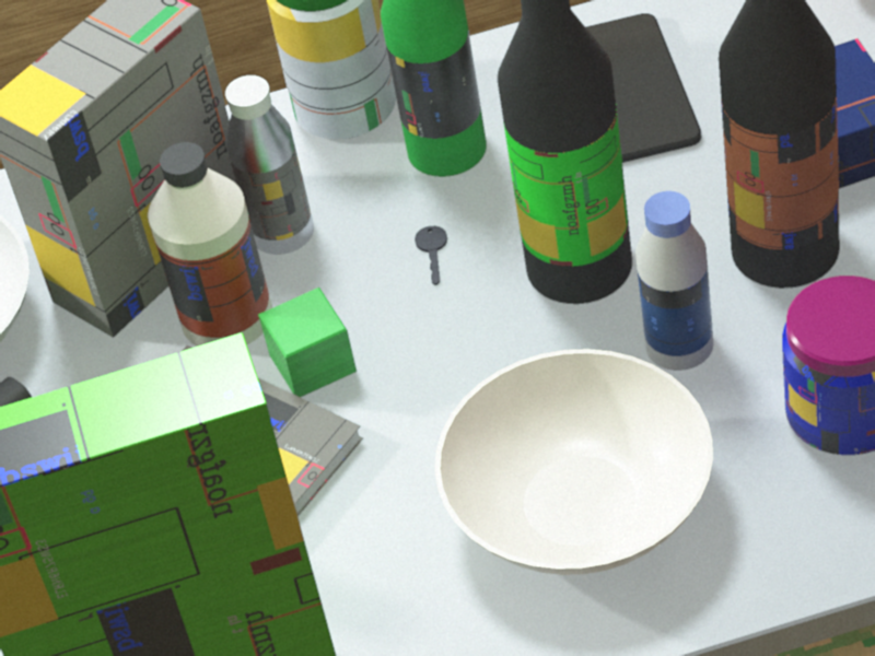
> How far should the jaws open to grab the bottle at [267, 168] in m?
0.05 meters
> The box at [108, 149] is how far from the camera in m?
1.79 meters
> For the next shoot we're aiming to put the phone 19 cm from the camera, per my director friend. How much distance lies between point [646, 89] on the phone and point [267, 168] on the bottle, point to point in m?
0.31 meters
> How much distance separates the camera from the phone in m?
1.97 meters
